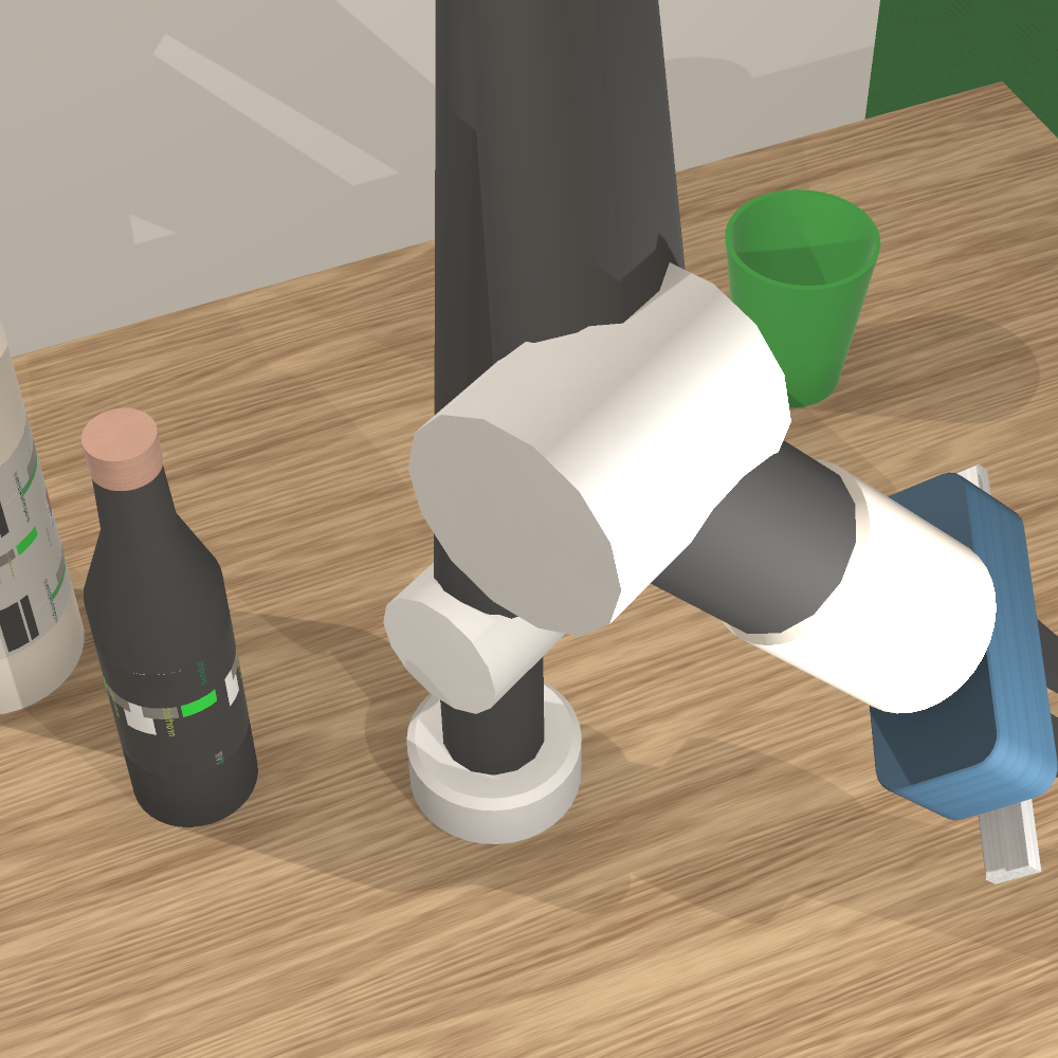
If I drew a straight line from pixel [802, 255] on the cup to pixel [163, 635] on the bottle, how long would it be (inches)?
18.2 inches.

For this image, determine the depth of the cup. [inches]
45.8 inches.

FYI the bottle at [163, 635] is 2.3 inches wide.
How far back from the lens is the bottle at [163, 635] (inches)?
34.7 inches.

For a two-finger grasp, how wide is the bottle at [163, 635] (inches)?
2.3 inches.

